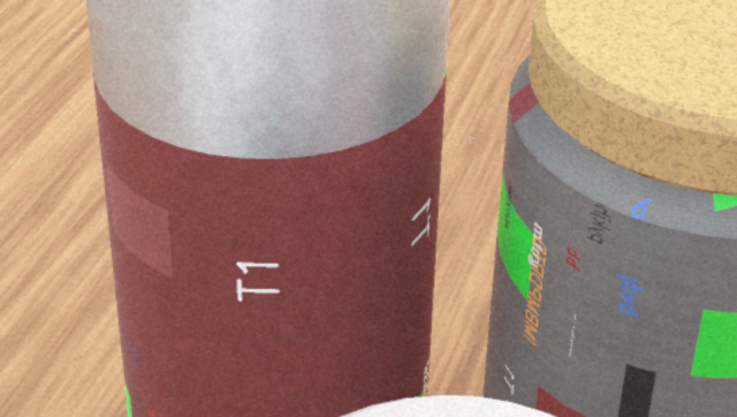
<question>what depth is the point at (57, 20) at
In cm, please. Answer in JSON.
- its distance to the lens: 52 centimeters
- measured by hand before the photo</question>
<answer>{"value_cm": 52}</answer>
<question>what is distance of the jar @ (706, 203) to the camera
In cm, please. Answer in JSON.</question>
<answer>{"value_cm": 24.8}</answer>
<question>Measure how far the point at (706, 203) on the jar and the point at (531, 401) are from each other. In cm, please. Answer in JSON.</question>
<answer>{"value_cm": 6.3}</answer>
